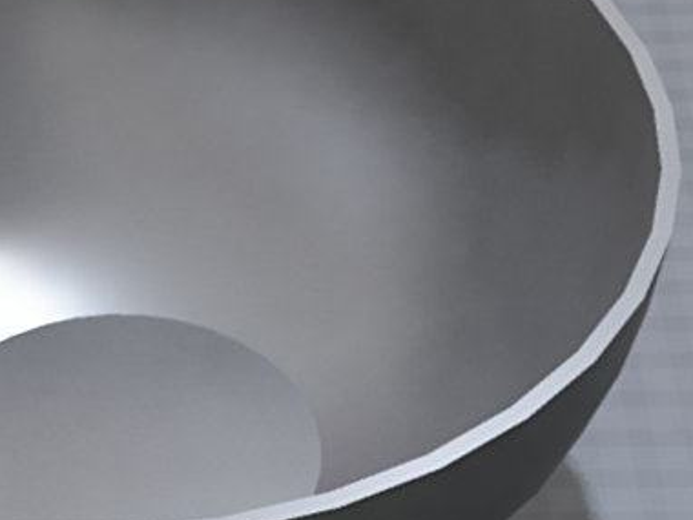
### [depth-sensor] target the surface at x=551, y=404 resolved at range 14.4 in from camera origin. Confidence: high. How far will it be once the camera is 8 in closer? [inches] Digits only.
6.4

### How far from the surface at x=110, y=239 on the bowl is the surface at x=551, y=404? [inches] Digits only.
5.8

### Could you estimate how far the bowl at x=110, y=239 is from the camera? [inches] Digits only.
19.3

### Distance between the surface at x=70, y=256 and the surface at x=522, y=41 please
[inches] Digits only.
3.8

